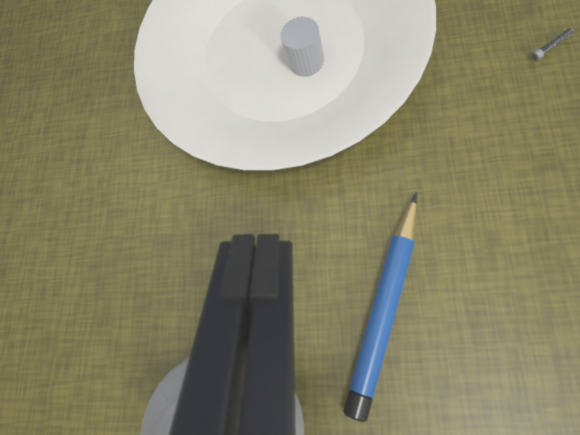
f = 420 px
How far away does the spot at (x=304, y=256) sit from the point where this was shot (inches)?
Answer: around 8.9 inches
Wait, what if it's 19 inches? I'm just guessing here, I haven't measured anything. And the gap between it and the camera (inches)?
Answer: around 8.9 inches
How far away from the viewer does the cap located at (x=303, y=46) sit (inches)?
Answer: around 9.2 inches
